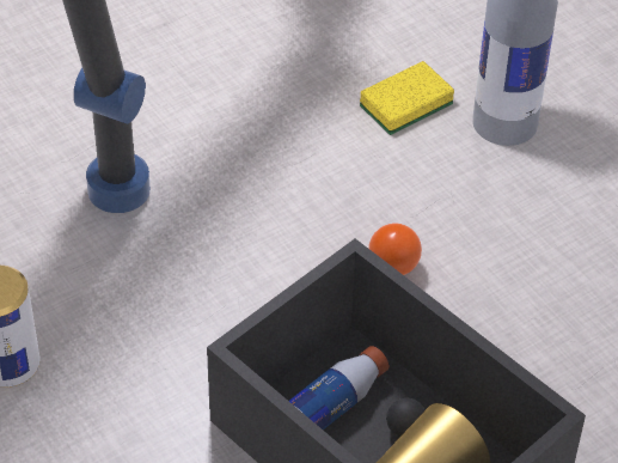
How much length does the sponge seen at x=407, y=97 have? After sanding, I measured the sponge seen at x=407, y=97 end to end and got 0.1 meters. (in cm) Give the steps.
True size ~ 10.0 cm (as stated)
There's nothing to calculate: the length is 10.0 cm.
